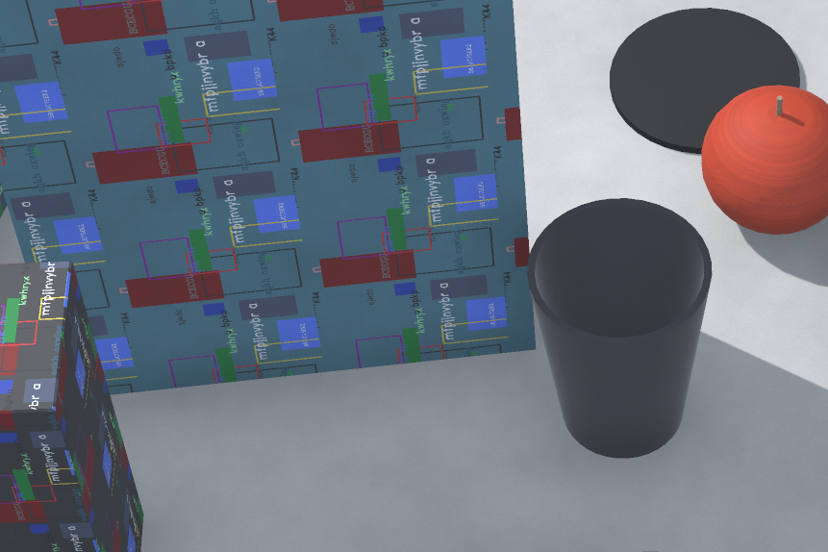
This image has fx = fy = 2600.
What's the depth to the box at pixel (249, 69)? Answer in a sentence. It's 959 mm away.
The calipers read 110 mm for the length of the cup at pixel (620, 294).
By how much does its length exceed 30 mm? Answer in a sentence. It works out to 80 mm.
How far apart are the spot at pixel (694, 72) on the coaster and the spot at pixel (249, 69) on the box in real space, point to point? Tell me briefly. Straight line: 310 mm.
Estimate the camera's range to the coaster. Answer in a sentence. The camera is 1227 mm from the coaster.
